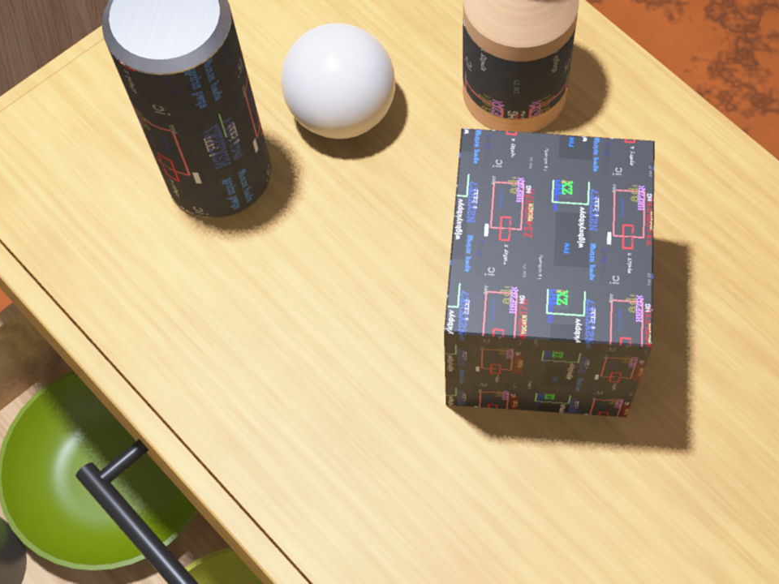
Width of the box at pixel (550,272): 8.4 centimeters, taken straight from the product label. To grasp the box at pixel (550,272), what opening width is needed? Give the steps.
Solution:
Actual span = 8.4 cm, as given
So the width is 8.4 cm.
